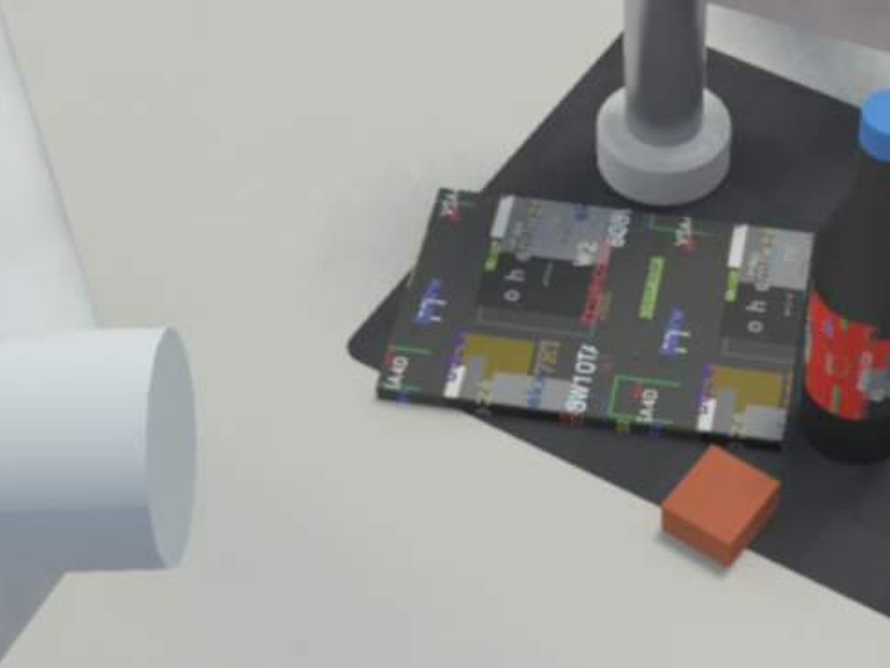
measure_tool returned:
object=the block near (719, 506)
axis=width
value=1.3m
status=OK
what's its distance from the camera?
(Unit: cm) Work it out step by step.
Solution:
1.3m can't be right, so I'll go by the picture.
Real size: about 4.7 cm
Edges: (681, 482), (759, 529)
Size in the image = sqrt((759 - 681)^2 + (529 - 482)^2) = 91 px
Focal length: about 2050 px
Depth = focal length * real size / size in the image = 2050 * 4.7 / 91 = 105.9 cm
